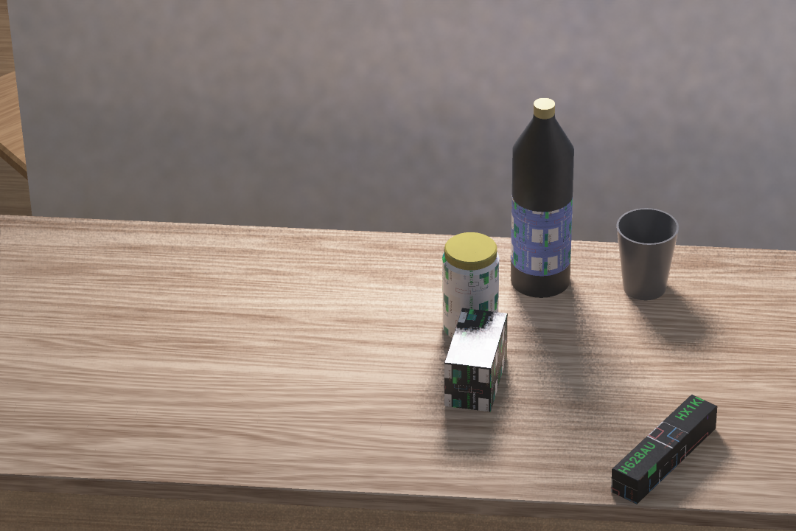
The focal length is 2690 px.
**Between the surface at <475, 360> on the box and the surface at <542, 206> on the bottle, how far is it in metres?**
approx 0.28 m

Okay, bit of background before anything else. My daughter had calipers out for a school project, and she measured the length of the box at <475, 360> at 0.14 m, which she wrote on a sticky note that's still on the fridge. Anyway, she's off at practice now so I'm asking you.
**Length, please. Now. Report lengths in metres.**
It's 0.14 m long.

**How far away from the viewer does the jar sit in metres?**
Depth: 3.67 m.

